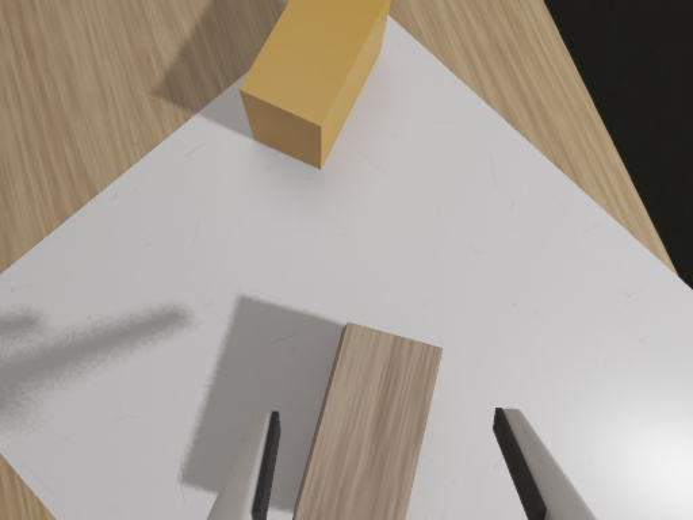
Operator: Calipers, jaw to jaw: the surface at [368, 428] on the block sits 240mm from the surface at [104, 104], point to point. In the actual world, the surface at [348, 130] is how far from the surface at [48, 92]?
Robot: 181mm
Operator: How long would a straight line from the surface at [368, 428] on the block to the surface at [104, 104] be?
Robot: 240mm
